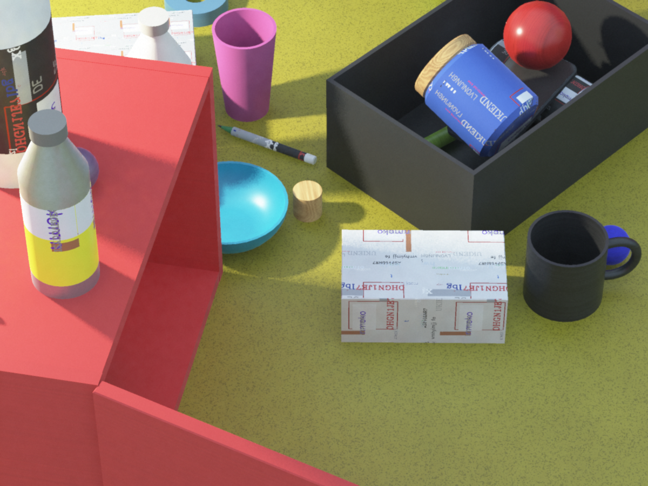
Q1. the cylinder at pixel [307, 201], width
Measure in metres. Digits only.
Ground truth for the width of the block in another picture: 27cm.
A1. 0.03

